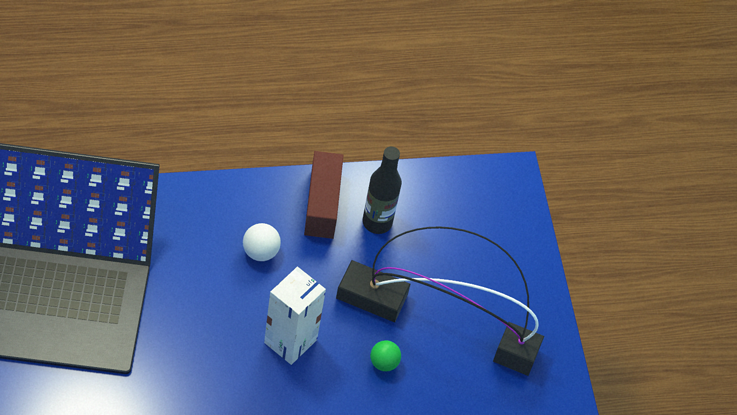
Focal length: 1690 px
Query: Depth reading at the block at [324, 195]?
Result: Approximately 10.6 feet.
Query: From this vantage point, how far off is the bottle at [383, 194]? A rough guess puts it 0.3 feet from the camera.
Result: Roughly 10.4 feet.
